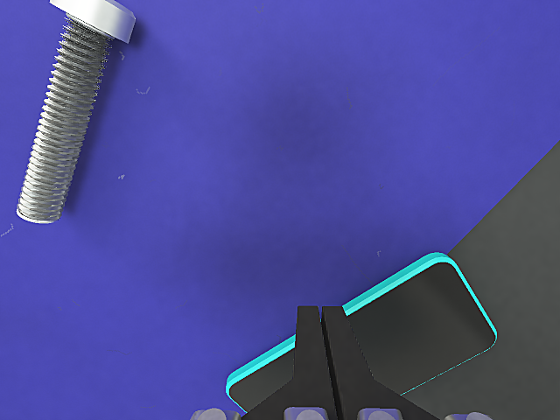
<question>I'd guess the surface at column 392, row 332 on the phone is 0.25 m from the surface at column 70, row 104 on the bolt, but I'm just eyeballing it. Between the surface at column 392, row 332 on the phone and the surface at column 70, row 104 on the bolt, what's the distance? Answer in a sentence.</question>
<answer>The surface at column 392, row 332 on the phone and the surface at column 70, row 104 on the bolt are 0.18 m apart.</answer>
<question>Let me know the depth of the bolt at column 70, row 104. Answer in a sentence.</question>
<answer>Relative to the camera, the bolt at column 70, row 104 sits at a depth of 0.11 m.</answer>
